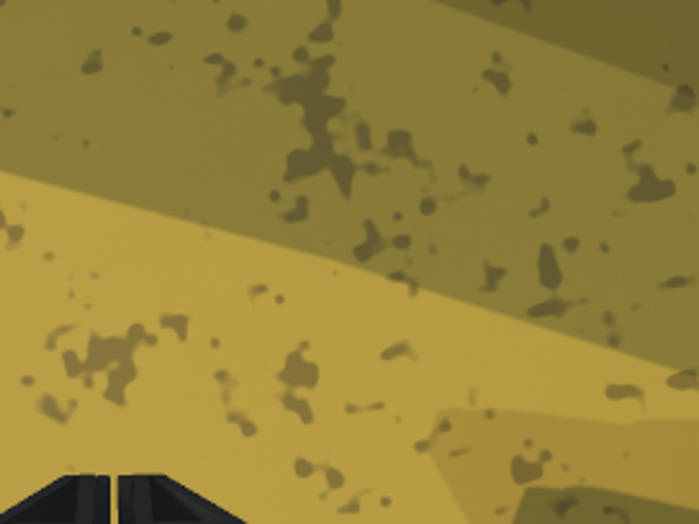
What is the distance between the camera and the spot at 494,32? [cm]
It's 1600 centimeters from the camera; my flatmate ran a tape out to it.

1600 centimeters can't be right. It looks like about 21.3 centimeters.

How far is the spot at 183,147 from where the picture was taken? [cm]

Depth: 20.7 centimeters.

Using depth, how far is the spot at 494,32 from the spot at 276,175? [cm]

Looks like 3.9 centimeters.

